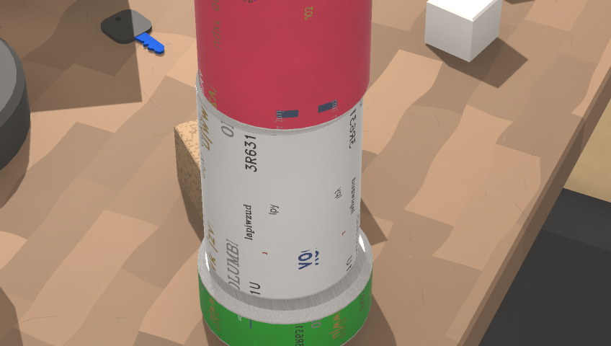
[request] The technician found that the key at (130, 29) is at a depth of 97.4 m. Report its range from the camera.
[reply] Roughly 97.4 cm. The 97.4 m figure must have the wrong number or unit.
